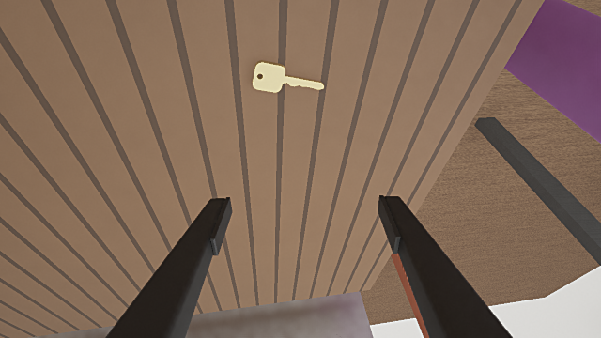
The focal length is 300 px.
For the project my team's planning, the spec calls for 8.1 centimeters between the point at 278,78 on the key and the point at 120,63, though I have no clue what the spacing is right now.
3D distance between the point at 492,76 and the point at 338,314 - 51.1 centimeters
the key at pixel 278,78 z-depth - 19.7 centimeters
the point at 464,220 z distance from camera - 240.4 centimeters
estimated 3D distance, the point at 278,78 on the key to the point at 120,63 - 9.5 centimeters
